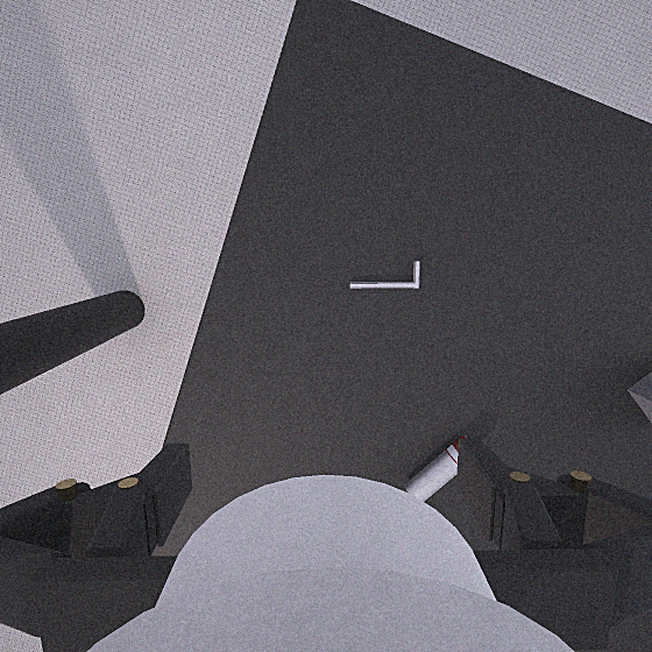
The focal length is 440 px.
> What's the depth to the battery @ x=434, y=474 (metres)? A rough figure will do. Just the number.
0.38
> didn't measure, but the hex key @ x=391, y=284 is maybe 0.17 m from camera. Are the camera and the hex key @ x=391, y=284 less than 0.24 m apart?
no
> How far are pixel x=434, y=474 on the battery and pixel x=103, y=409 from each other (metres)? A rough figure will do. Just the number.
0.92
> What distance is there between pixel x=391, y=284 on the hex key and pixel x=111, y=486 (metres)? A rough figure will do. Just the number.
0.28
